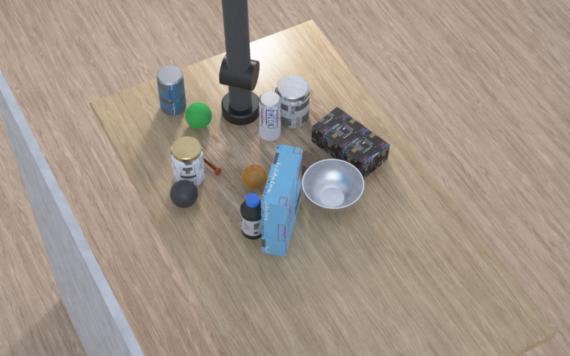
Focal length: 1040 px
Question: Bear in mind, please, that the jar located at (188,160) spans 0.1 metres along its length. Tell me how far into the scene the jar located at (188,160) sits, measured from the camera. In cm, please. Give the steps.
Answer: Actual size ≈ 10.0 cm (your figure)
Endpoints: (185, 136), (189, 180)
Apparent size = sqrt((189 - 185)^2 + (180 - 136)^2) = 44 px
Distance = focal length * actual size / apparent size = 1040 * 10.0 / 44 = 236.4 cm
